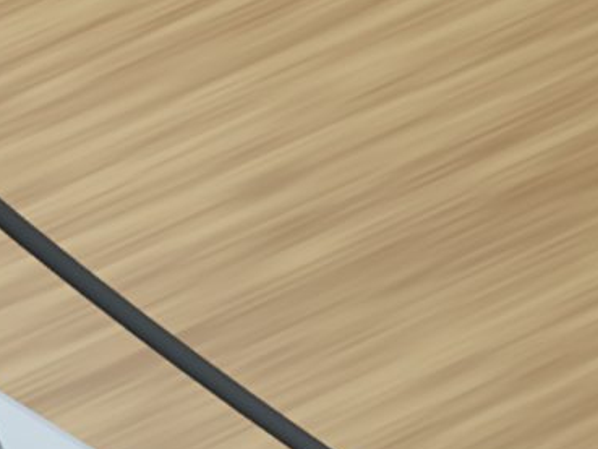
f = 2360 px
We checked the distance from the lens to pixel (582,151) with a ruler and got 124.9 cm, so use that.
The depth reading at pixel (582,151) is 124.9 cm.
